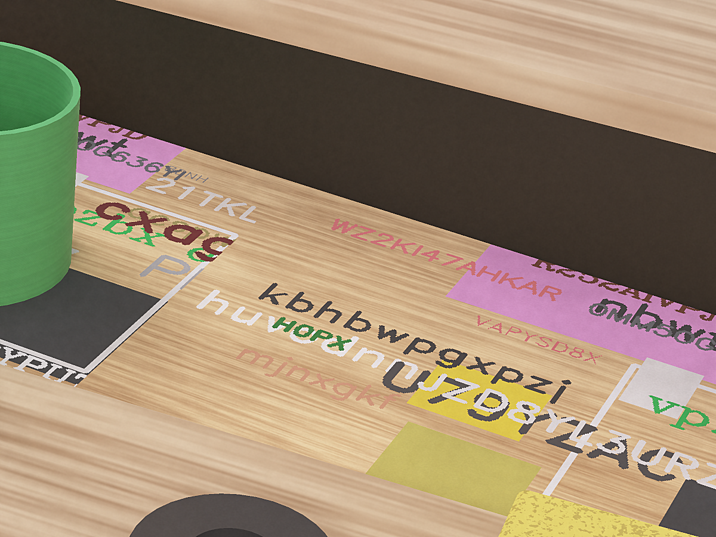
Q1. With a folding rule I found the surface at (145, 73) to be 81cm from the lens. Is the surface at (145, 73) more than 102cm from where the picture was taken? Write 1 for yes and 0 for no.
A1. 0

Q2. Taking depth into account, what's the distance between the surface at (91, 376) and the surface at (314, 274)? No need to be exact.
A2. 10cm

